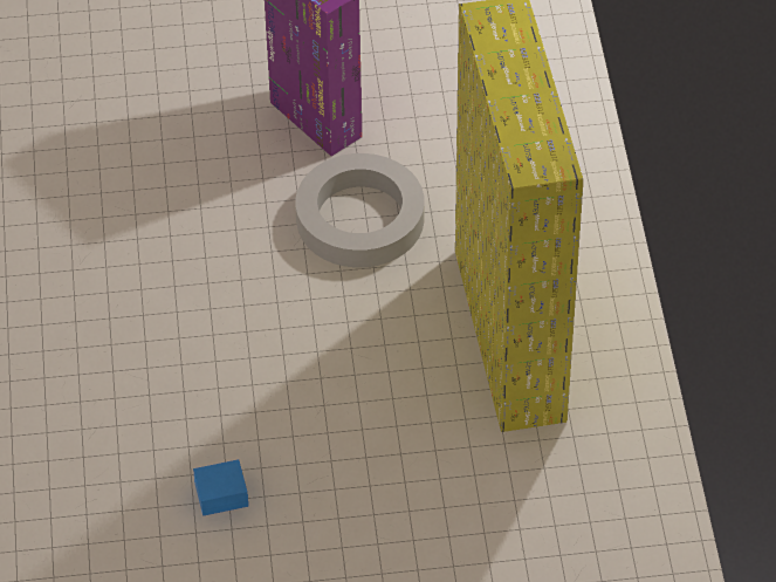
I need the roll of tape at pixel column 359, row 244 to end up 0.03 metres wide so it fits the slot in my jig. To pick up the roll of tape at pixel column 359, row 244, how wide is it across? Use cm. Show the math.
Distance from the camera ≈ 248.7 cm
Endpoints: (296, 210), (424, 210)
Size in pixels = 424 − 296 = 128 px
Focal length ≈ 2800 px
Actual size = distance from the camera × size in pixels ÷ focal length = 248.7 × 128 ÷ 2800 = 11.4 cm
